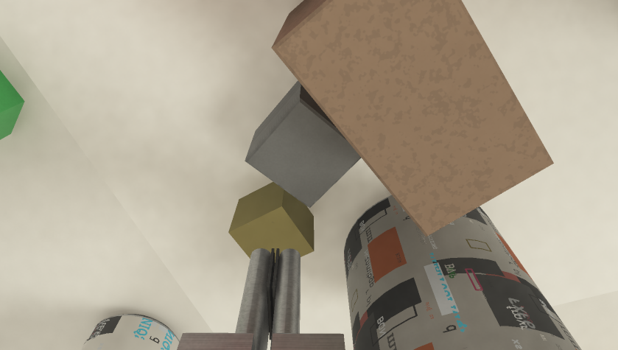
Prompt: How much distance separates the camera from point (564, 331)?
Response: 0.117 metres

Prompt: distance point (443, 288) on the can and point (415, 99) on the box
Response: 0.067 metres

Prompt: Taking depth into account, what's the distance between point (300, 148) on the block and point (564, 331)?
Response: 0.1 metres

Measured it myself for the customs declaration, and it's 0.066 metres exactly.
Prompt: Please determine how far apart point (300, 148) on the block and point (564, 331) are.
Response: 0.066 metres

